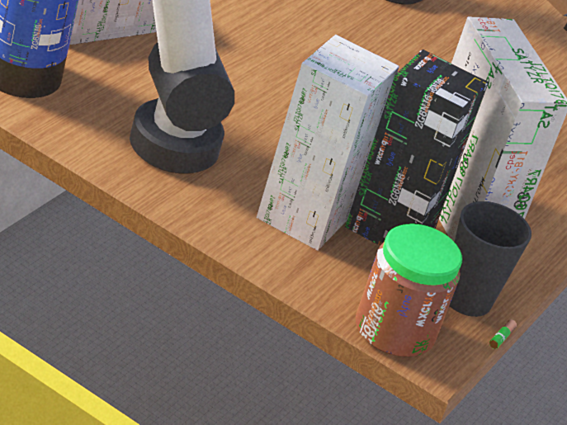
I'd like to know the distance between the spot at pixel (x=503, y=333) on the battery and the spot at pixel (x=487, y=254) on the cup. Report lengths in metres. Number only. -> 0.09
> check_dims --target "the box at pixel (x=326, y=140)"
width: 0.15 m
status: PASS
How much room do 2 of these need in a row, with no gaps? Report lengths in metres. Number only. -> 0.3
